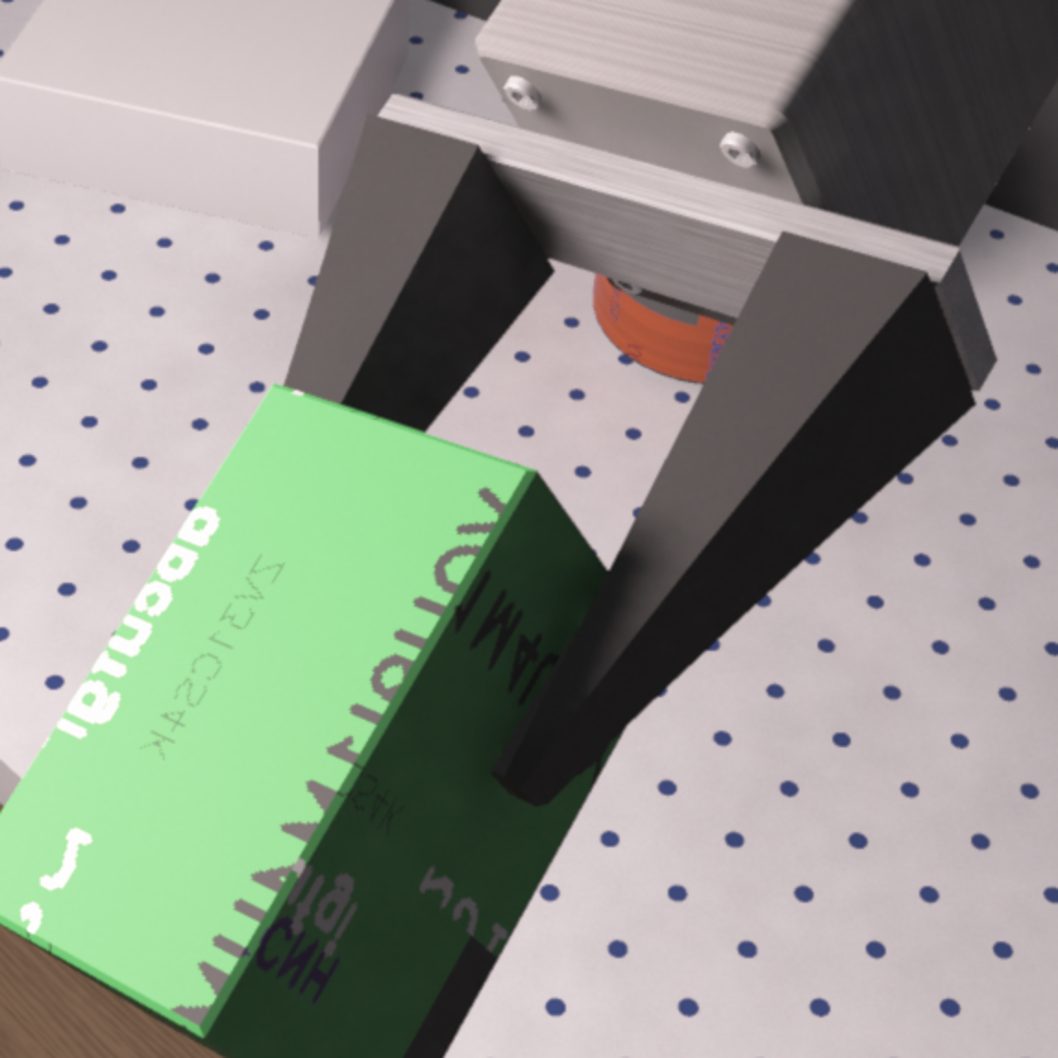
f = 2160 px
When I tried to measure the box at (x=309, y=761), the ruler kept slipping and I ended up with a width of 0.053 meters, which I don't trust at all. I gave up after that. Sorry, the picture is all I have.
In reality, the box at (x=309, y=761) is 0.062 meters wide.
